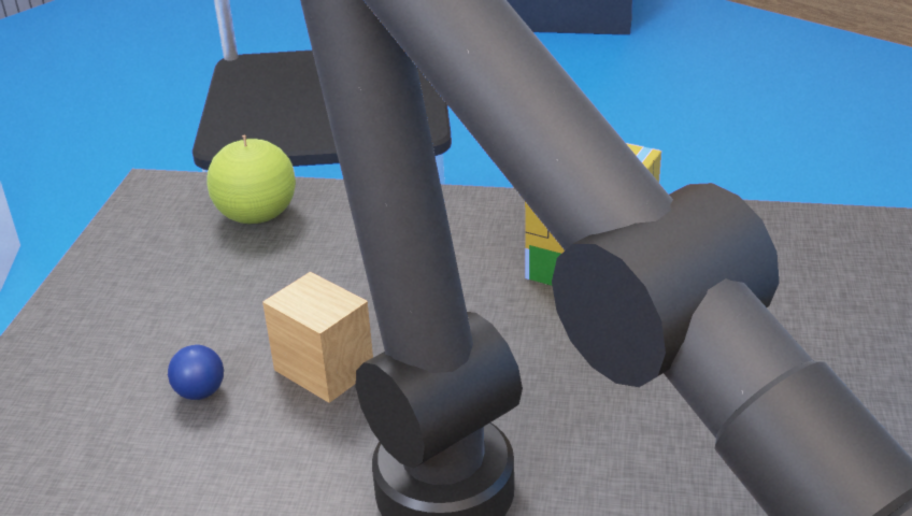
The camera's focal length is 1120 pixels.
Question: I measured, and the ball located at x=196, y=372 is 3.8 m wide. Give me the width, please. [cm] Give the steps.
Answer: 3.8 m can't be right, so I'll go by the picture.
Distance from the camera ≈ 79.6 cm
Edge pixels: (168, 372), (223, 372)
Size in pixels = 223 - 168 = 55 px
True size = distance from the camera · size in pixels / focal length = 79.6 · 55 / 1120 = 3.9 cm
